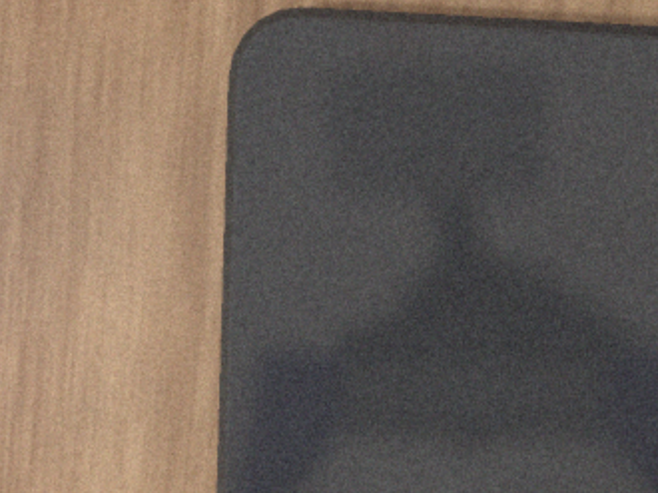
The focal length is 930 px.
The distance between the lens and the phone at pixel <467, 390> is 13.3 cm.
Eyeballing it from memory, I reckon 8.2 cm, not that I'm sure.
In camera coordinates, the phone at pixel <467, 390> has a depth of 13.3 cm.
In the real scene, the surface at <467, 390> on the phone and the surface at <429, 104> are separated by 4.1 cm, point to point.
